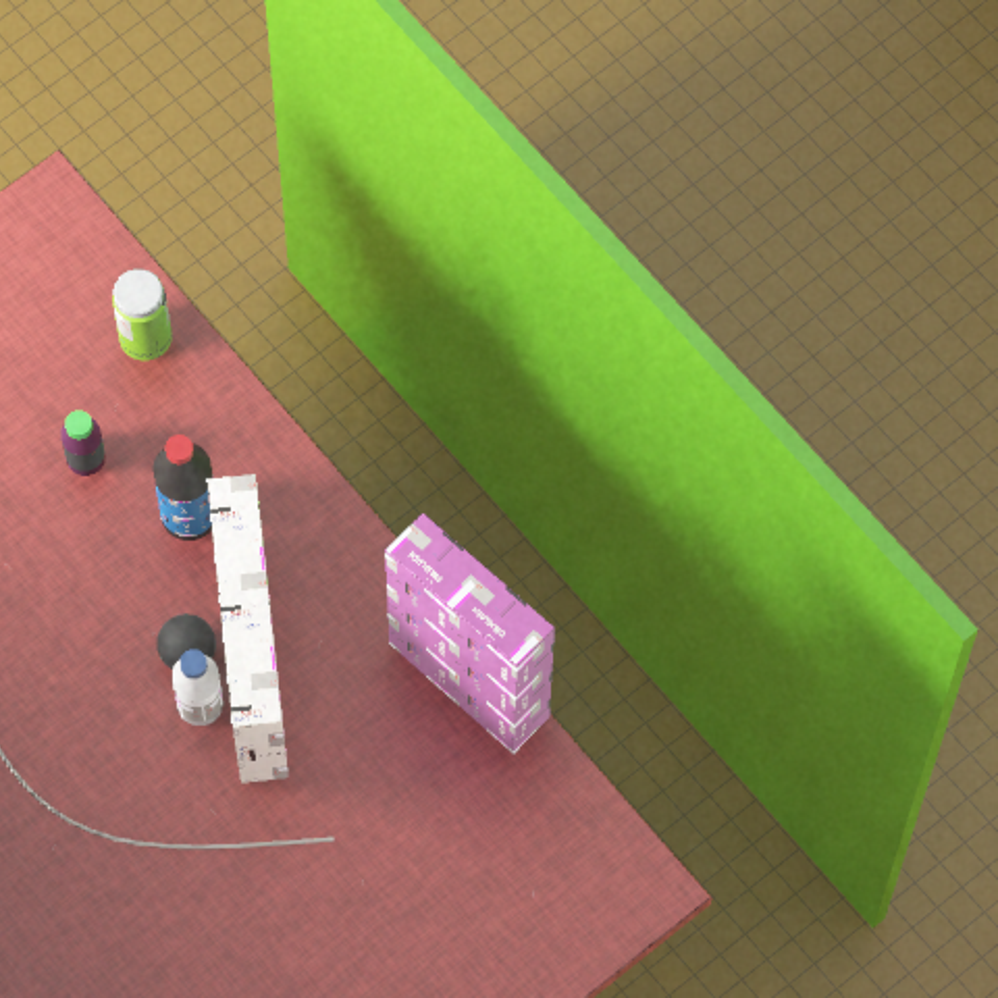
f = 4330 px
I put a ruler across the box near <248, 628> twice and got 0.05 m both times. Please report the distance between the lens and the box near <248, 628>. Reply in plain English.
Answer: The camera is 4.34 m from the box near <248, 628>.
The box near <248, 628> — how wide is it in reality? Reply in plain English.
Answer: That's given as 0.05 m.
